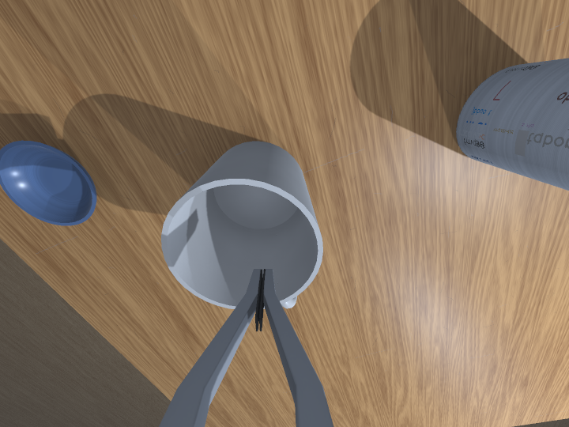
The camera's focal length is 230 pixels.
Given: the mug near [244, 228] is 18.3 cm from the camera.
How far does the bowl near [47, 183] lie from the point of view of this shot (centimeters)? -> Depth: 16.6 cm.
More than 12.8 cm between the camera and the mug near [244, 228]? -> Yes.
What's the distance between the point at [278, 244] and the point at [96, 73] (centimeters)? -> I get 15.4 cm.
